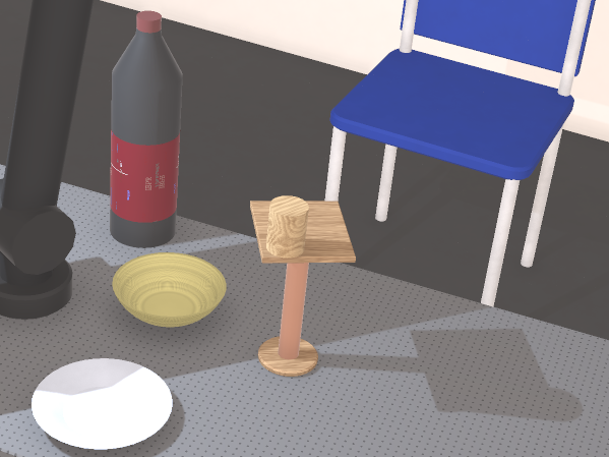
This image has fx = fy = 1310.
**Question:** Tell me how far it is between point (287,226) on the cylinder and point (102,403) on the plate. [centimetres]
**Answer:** 29 cm

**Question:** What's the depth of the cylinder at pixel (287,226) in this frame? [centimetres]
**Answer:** 139 cm

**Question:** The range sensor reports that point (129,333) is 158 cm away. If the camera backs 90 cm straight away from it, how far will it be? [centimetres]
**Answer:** 248 cm

